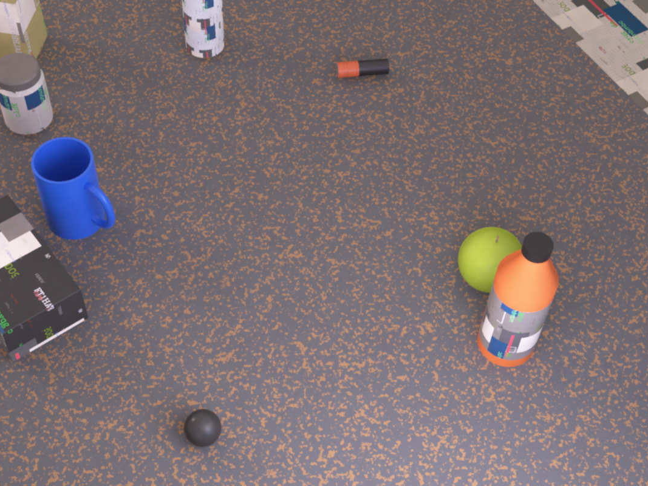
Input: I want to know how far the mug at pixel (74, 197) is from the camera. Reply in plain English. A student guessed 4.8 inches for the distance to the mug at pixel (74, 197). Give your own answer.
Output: Roughly 48.4 inches.
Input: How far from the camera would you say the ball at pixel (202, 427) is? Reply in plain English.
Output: Roughly 43.7 inches from the viewpoint.
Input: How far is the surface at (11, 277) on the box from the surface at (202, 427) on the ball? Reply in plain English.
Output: roughly 11 inches
